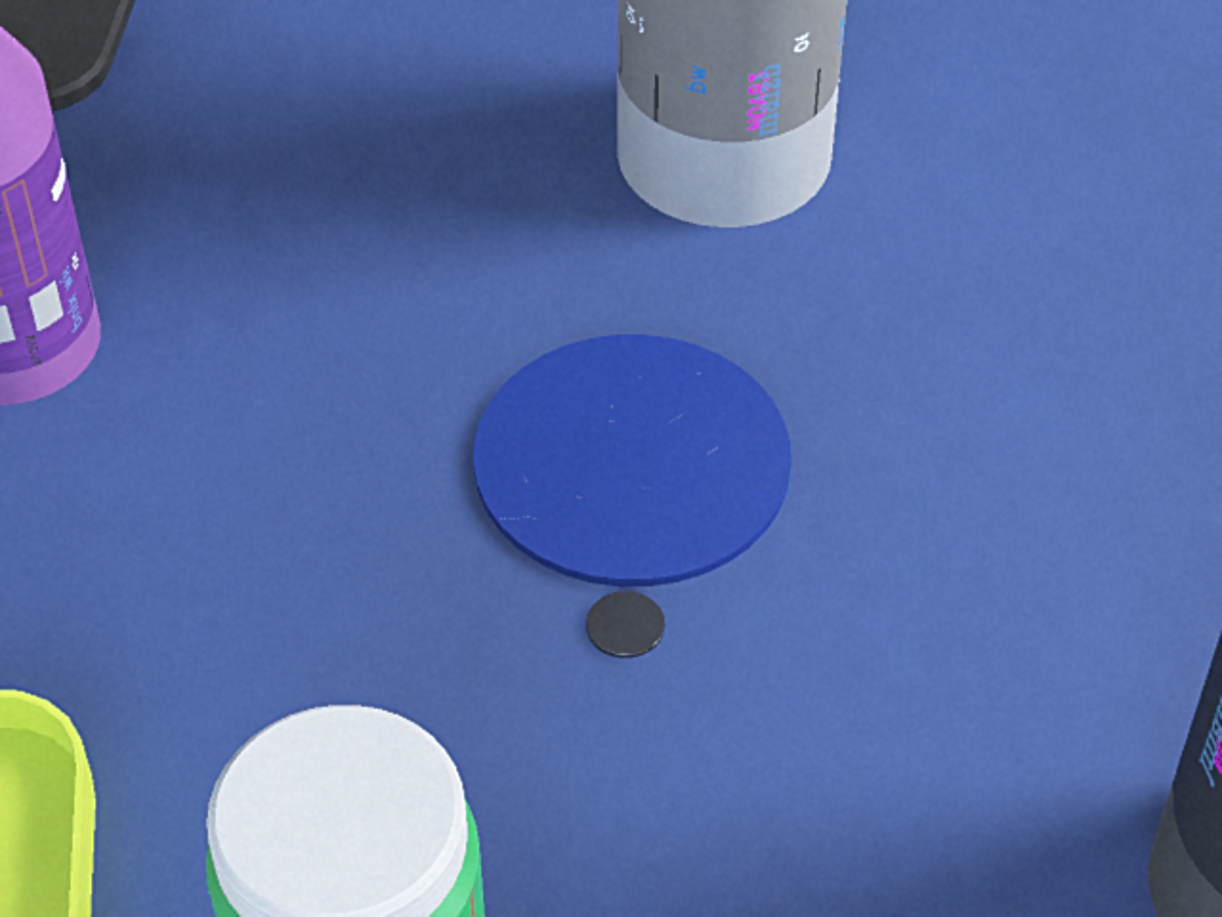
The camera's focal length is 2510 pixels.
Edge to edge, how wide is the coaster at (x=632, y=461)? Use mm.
100 millimeters wide.

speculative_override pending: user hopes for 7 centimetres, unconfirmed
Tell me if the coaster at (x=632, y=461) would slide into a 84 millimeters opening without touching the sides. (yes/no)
No

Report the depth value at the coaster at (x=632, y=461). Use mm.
Approximately 795 millimeters.

